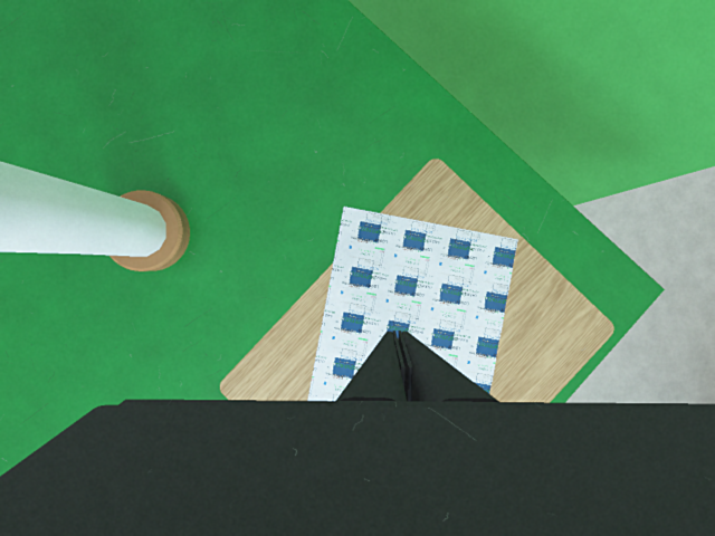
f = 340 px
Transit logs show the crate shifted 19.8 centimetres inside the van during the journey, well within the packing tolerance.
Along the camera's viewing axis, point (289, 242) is 39.4 centimetres out.
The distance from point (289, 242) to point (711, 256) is 180.6 centimetres.
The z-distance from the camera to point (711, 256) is 137 centimetres.
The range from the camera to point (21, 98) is 38.8 centimetres.
